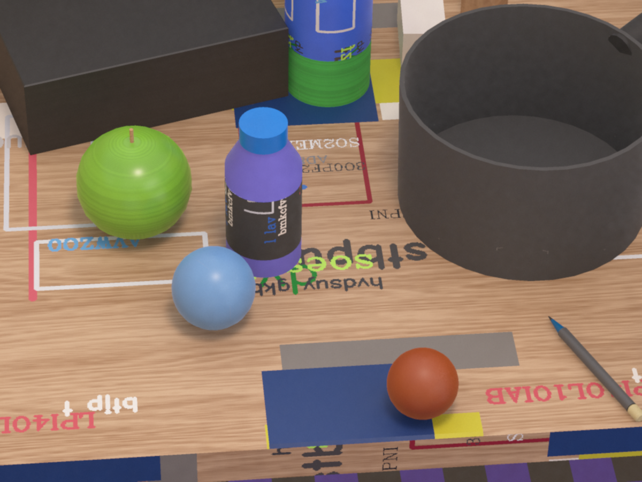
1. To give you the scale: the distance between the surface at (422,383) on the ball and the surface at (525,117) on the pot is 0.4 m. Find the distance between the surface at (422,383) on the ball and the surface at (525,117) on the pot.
No need to estimate: it's 0.4 m.
